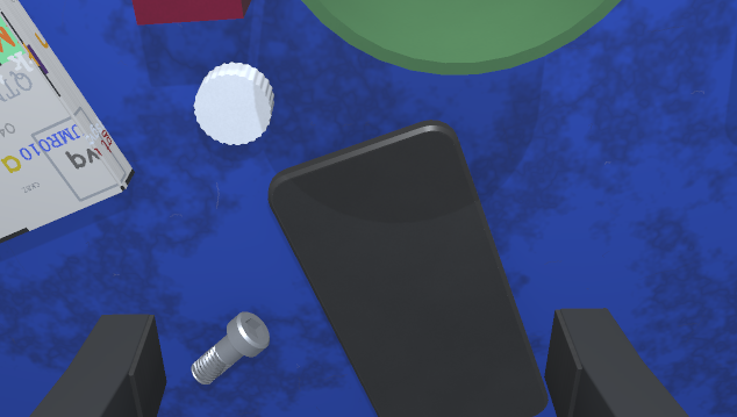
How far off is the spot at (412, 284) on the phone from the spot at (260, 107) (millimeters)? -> 100
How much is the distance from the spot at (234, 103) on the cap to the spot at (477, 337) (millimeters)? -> 148
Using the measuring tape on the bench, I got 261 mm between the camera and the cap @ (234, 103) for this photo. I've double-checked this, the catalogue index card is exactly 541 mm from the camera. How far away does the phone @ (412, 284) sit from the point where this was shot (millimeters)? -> 309
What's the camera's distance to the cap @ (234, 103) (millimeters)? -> 261
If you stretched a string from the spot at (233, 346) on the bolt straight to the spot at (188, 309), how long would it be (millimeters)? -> 27
